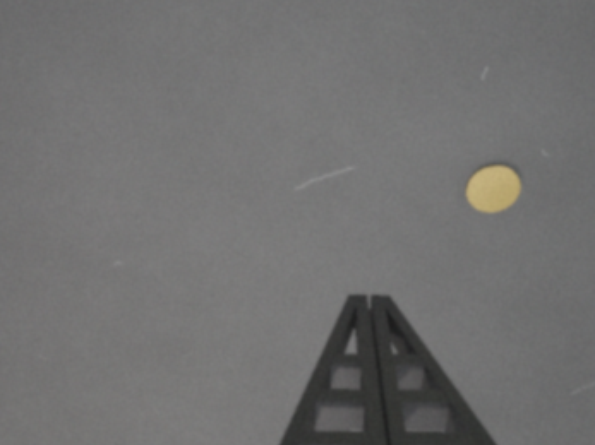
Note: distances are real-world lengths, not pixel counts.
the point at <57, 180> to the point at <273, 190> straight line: 8.6 cm
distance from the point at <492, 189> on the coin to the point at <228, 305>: 12.4 cm
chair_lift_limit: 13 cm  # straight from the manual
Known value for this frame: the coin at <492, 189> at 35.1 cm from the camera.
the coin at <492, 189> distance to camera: 35.1 cm
